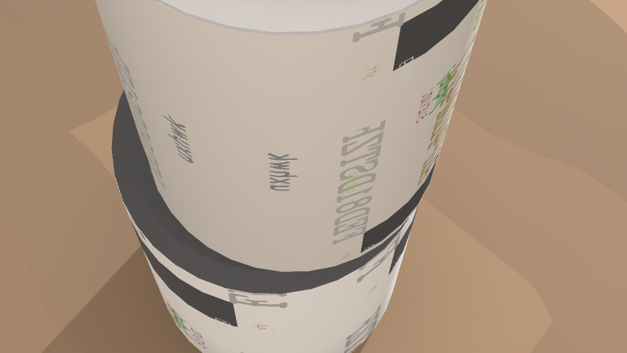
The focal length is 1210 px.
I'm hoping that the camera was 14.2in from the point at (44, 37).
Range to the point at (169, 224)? 10.6in
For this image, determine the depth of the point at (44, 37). 16.1in
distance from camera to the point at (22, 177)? 15.4in
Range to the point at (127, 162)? 10.9in
